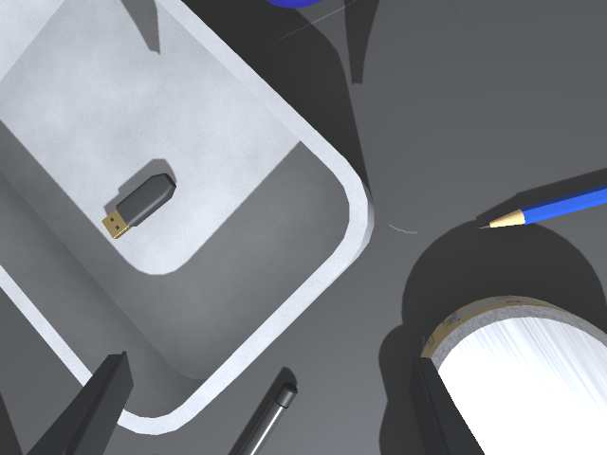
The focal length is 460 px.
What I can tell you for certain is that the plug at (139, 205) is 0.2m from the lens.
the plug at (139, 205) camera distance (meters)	0.2
